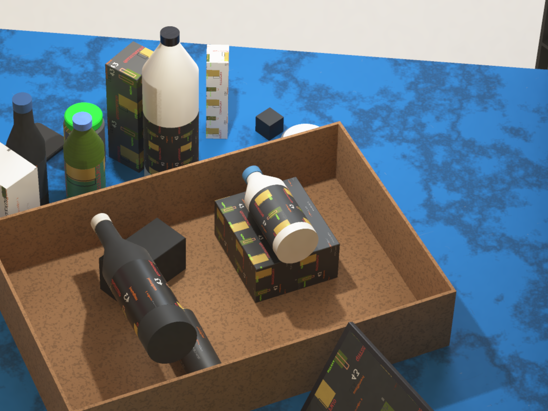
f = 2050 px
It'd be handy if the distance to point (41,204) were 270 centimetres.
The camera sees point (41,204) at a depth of 325 centimetres.
